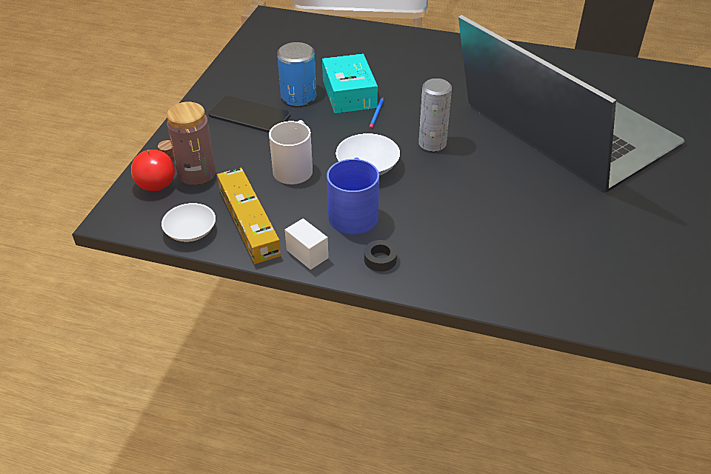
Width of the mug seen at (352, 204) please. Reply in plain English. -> My estimate is 0.08 m.
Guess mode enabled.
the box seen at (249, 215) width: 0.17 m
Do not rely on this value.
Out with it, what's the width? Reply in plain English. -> Approximately 0.05 m.
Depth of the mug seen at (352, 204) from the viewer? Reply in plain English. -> It's 1.23 m away.
